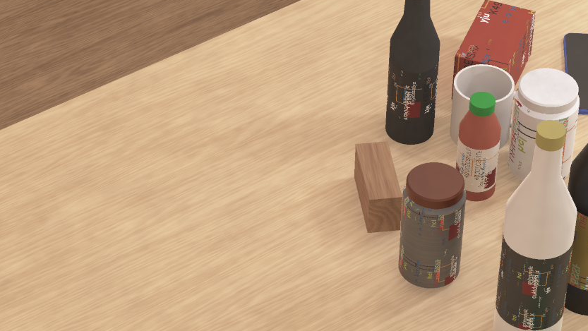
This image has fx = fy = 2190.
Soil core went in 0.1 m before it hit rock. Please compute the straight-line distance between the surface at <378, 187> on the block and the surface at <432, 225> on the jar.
0.14 m
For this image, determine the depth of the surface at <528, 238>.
2.33 m or so.
